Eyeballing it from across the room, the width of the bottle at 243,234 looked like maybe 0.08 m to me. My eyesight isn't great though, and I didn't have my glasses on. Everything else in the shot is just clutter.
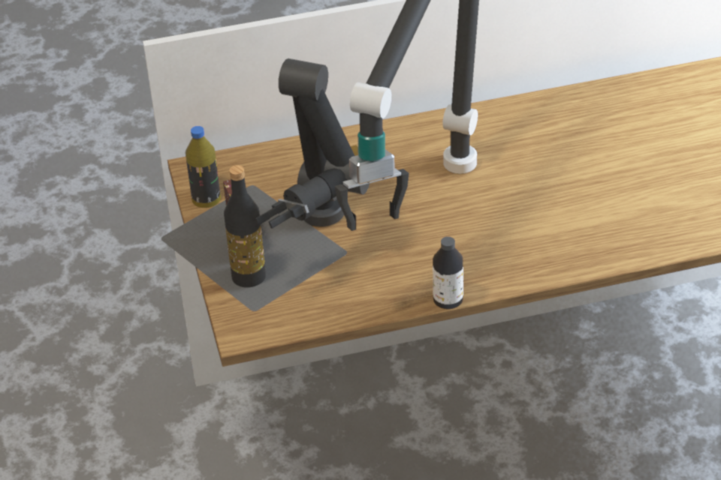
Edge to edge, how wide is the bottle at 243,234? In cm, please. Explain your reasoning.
Depth ≈ 345.1 cm
Opposite edges: (225, 228), (256, 224)
Size in the image = √((256 - 225)² + (228 - 224)²) = 31 px
Focal length ≈ 1630 px
Actual size = depth · size in the image / focal length = 345.1 · 31 / 1630 = 6.6 cm
